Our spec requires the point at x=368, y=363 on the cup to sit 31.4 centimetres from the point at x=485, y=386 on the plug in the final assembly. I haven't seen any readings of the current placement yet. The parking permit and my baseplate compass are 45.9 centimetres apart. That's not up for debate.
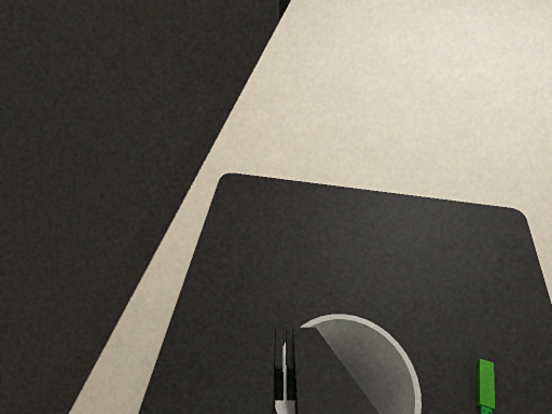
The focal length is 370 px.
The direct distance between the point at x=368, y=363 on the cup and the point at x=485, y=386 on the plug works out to 11.8 centimetres.
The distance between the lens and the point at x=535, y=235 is 36.9 centimetres.
